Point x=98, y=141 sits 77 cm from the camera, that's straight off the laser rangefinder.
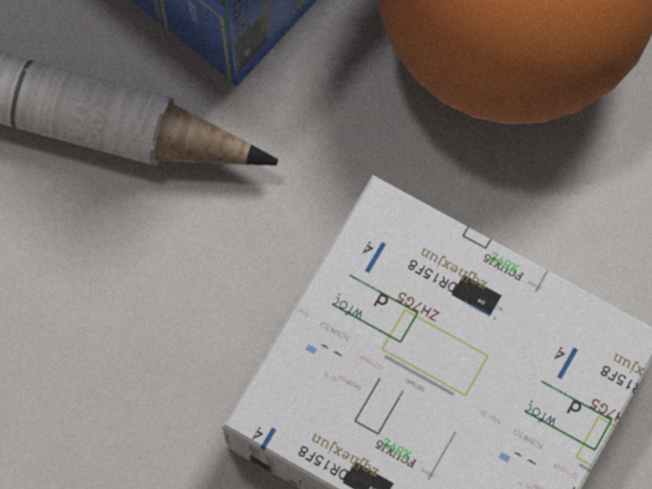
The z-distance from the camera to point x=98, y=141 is 77 cm.
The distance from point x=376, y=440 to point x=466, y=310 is 4.9 cm.
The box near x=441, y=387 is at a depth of 72.8 cm.
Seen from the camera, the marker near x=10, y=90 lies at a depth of 76.9 cm.
